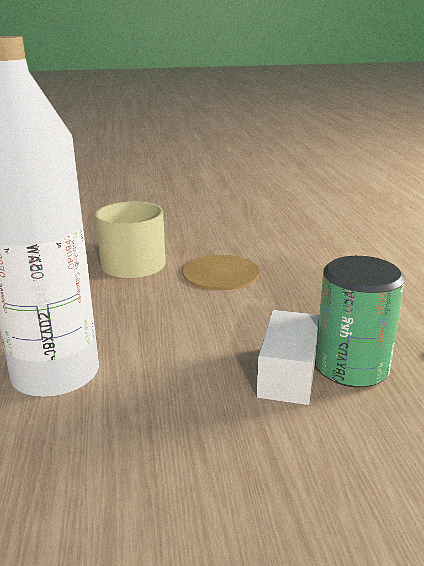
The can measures 7.2 centimetres across.
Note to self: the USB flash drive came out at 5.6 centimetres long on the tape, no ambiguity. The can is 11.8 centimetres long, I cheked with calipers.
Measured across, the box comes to 4.7 centimetres.
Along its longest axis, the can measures 11.8 centimetres.
